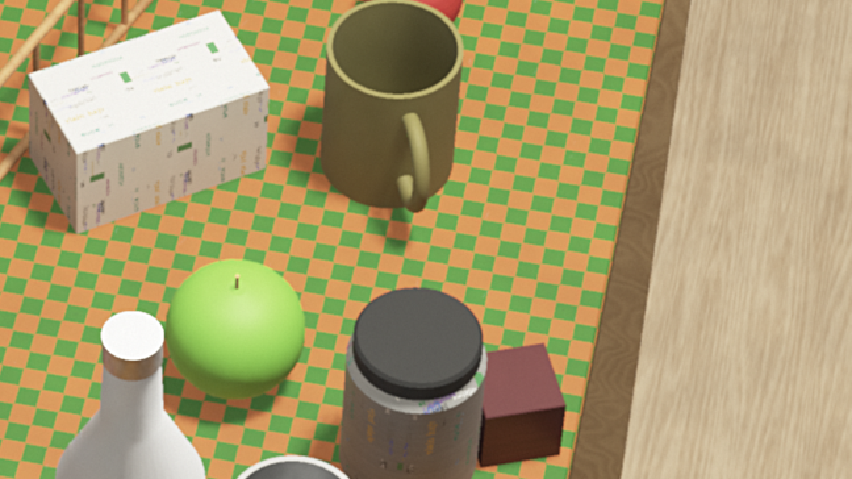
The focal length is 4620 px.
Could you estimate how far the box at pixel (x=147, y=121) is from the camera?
2.66 m
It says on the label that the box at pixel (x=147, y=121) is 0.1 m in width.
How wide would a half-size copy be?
0.05 m
